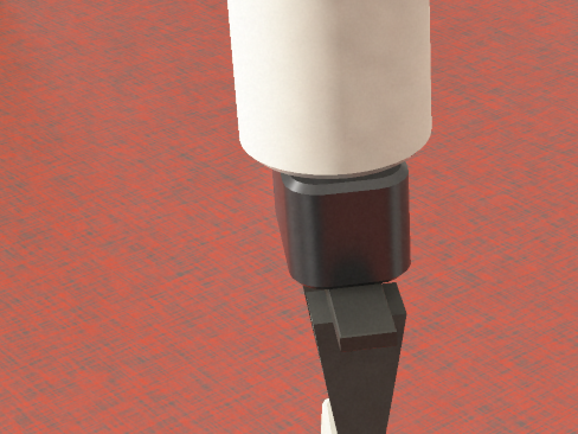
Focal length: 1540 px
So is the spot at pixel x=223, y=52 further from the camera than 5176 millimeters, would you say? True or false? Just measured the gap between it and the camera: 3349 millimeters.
False
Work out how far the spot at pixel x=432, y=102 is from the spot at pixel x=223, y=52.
513 millimeters
